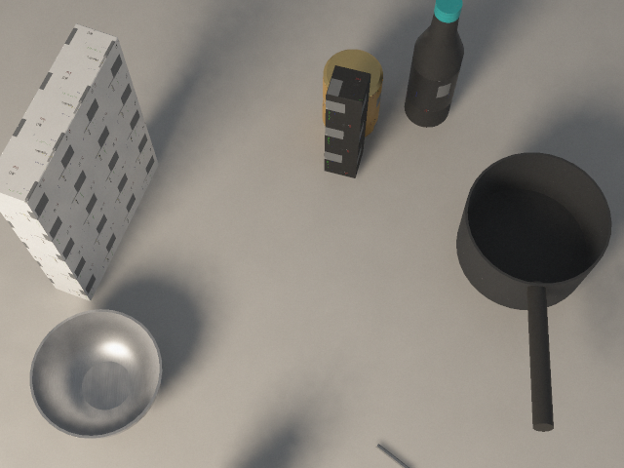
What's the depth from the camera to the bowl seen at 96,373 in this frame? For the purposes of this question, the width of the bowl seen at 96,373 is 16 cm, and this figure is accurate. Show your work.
Physical size ≈ 16.0 cm (from the question)
Edge pixels: (39, 345), (153, 402)
Size in the image = √((153 - 39)² + (402 - 345)²) = 127 px
Focal length ≈ 970 px
Depth = focal length × physical size / size in the image = 970 × 16.0 / 127 = 122.2 cm
